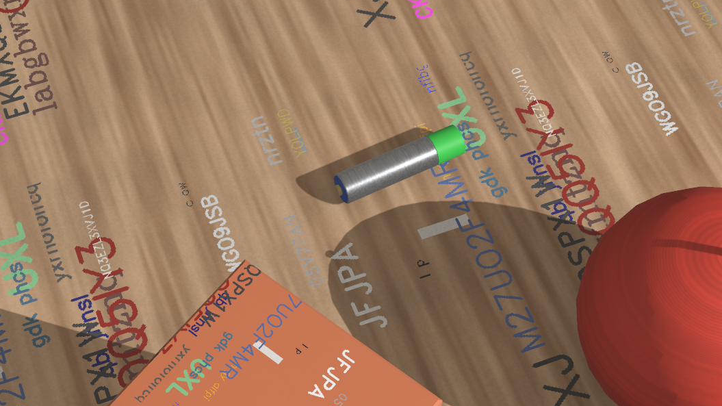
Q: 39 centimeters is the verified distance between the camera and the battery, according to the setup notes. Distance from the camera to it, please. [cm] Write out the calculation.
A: Distance = 39.0 cm (as stated)
Answer: 39.0 cm
